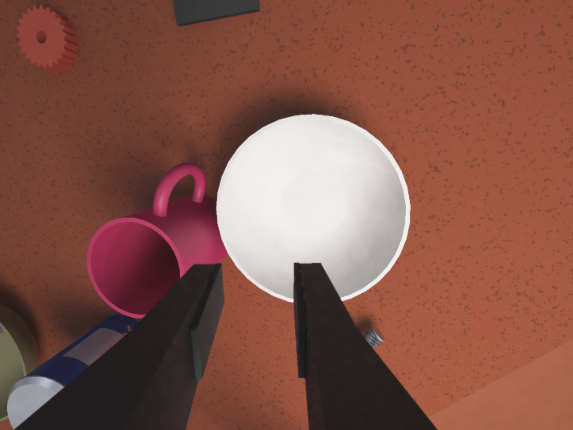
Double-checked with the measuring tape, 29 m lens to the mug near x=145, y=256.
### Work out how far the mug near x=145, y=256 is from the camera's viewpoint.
Roughly 29.1 cm. The 29 m figure must have the wrong number or unit.

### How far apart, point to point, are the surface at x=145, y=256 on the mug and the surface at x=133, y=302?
5.4 cm

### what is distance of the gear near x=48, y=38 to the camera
30.2 cm

